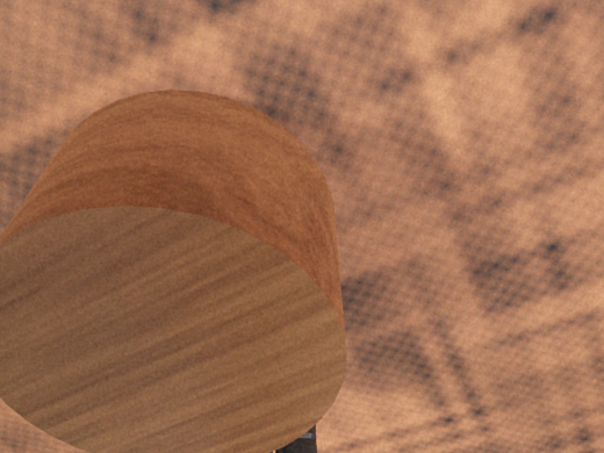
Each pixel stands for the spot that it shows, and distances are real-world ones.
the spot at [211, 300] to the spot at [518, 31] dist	5 cm
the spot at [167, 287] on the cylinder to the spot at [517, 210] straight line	5 cm
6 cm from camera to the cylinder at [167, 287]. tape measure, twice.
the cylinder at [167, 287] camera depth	6 cm
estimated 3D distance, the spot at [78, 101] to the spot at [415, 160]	4 cm
